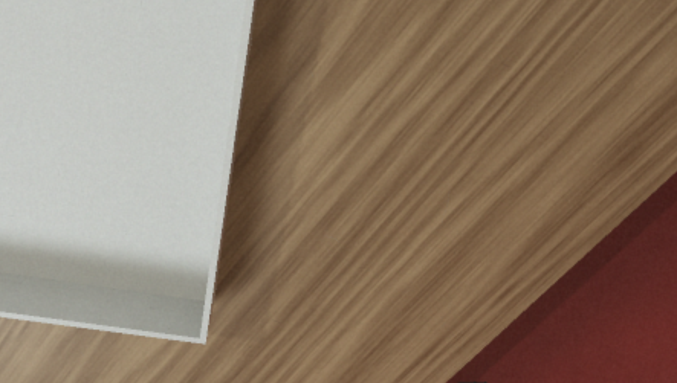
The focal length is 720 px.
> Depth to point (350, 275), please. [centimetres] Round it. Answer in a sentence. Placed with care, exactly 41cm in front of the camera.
Relative to the camera, point (350, 275) sits at a depth of 41cm.
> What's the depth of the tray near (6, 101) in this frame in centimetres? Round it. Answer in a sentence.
The tray near (6, 101) is at a depth of 36cm.
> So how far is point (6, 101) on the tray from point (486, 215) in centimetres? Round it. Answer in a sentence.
The direct distance between point (6, 101) on the tray and point (486, 215) works out to 25cm.
